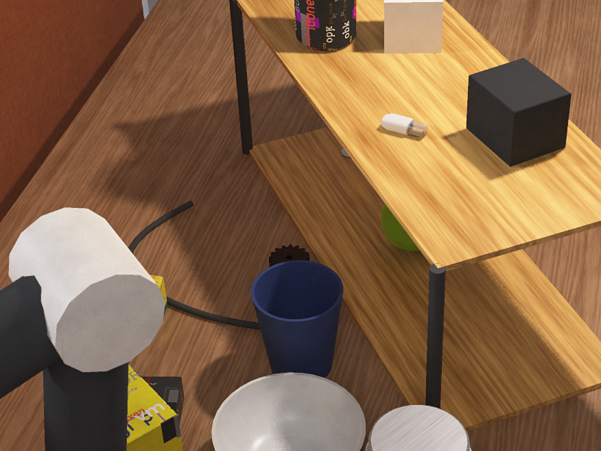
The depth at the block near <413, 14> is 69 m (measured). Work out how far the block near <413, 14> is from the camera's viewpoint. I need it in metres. About 1.21 m, going by the photo. Is 69 m a typo?
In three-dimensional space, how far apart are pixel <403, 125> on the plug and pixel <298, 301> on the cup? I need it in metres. roughly 0.2 m
